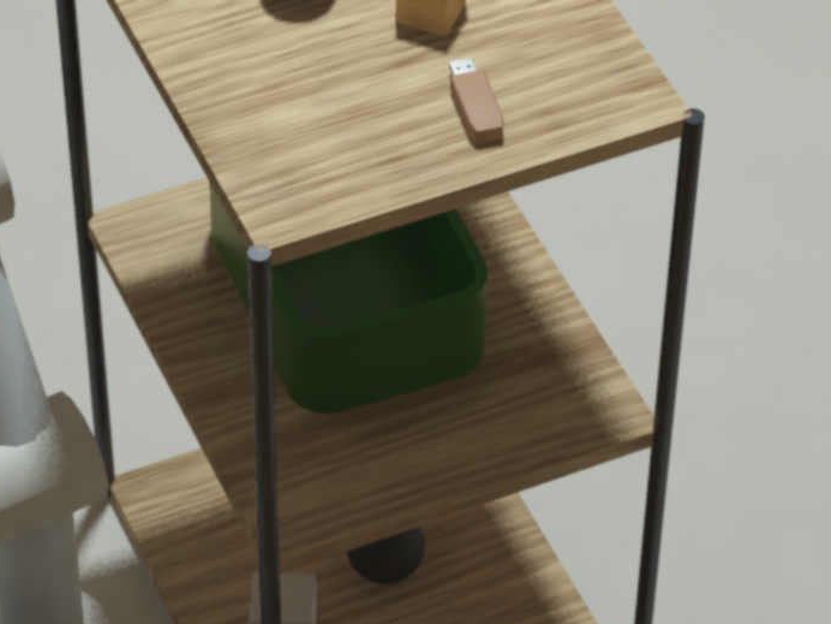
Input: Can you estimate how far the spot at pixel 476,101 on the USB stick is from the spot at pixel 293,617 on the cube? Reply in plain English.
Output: Straight-line distance, the spot at pixel 293,617 on the cube to the spot at pixel 476,101 on the USB stick: 0.47m.
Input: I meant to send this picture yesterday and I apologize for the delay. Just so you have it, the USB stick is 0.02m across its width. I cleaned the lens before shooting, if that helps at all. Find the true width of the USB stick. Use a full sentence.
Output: The USB stick has a width of 0.02m.
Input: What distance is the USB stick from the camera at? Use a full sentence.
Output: The depth at the USB stick is 1.75m.
